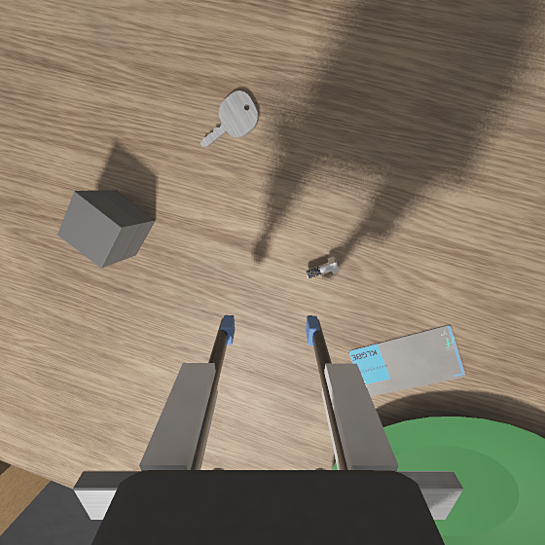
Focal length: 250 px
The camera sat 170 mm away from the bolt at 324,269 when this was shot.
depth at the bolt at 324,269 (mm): 170
